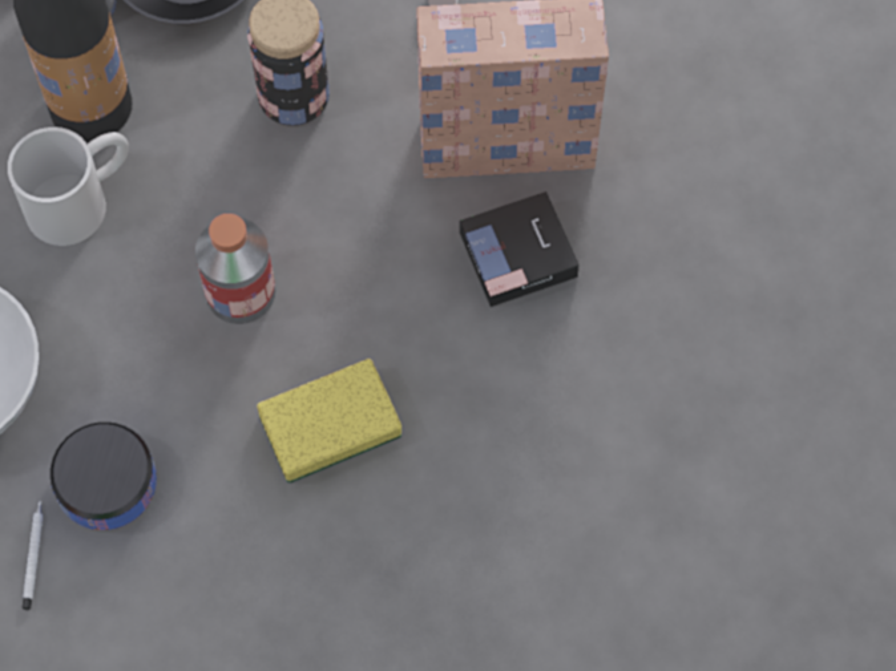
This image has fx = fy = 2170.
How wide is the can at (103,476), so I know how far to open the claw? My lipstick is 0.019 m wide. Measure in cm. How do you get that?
Distance from the camera ≈ 178.2 cm
Edge pixels: (57, 499), (150, 452)
Size in pixels = sqrt((150 - 57)^2 + (499 - 452)^2) = 104 px
True size = distance from the camera * size in pixels / focal length = 178.2 * 104 / 2170 = 8.5 cm
